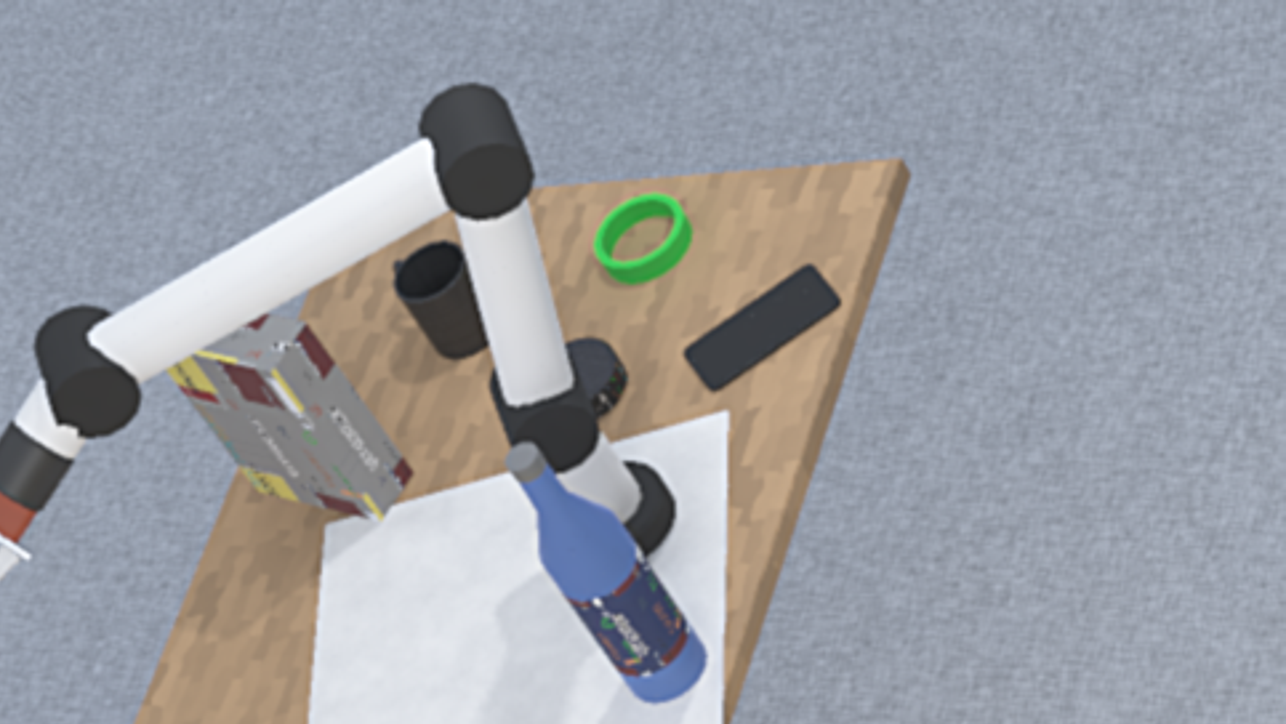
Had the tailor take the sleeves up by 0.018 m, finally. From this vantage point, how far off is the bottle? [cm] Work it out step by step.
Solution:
Actual size ≈ 7.5 cm
Opposite edges: (563, 595), (635, 545)
Apparent size = √((635 − 563)² + (595 − 545)²) = 88 px
Focal length ≈ 4990 px
Depth = focal length × actual size ÷ apparent size = 4990 × 7.5 ÷ 88 = 425.3 cm
